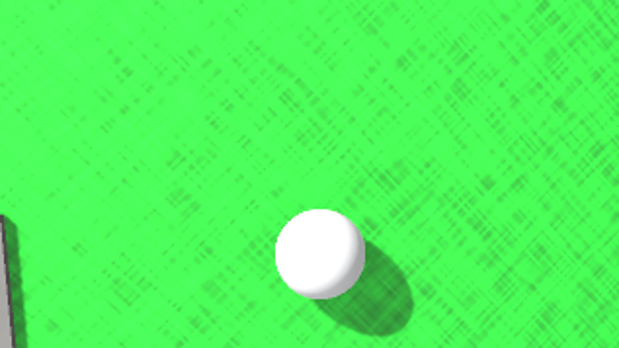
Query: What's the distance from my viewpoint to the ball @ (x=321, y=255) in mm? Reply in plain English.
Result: That's 207 mm.
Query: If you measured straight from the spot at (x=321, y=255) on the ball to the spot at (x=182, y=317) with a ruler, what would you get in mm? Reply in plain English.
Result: Straight line: 52 mm.
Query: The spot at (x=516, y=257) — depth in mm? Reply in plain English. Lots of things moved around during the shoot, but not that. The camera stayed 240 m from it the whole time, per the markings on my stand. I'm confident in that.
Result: Roughly 242 mm. The 240 m figure must have the wrong number or unit.
